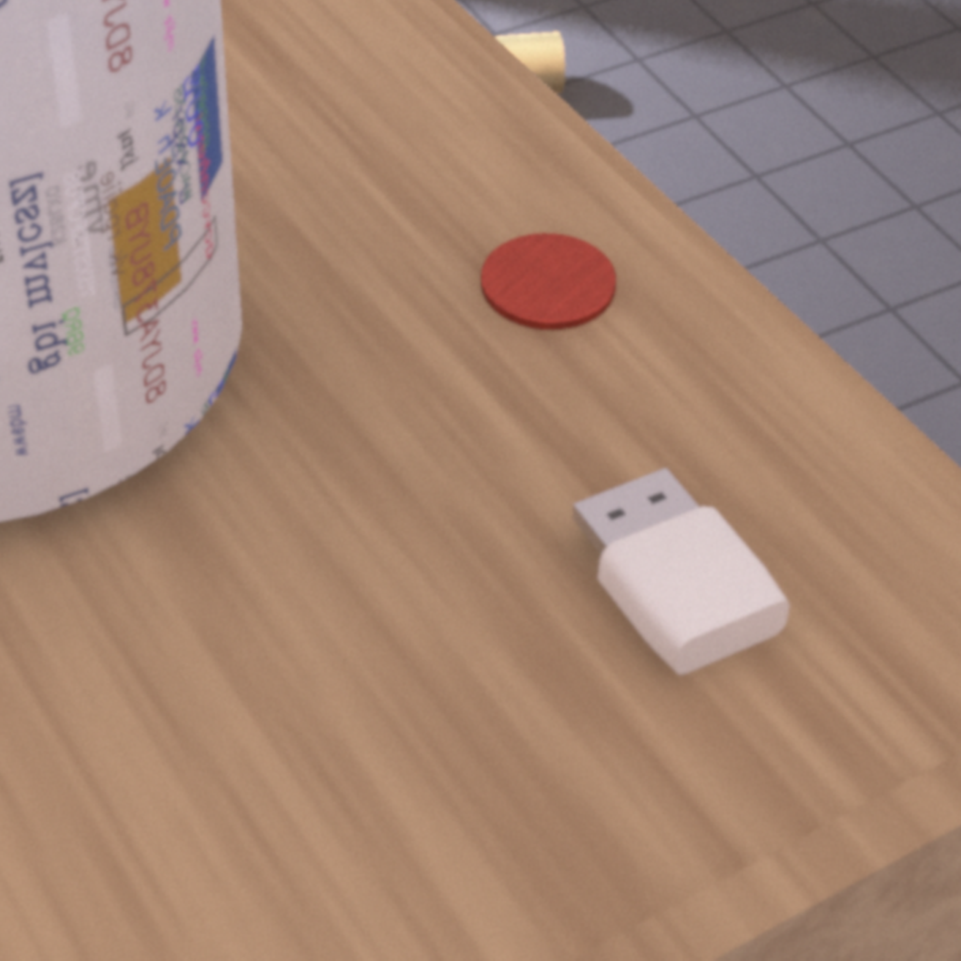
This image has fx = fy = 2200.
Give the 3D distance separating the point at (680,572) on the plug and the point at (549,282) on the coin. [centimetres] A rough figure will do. 6cm
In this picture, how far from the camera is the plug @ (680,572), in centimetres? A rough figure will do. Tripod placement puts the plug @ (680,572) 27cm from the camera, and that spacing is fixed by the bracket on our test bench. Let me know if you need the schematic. 27cm
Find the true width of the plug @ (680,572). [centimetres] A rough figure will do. 2cm
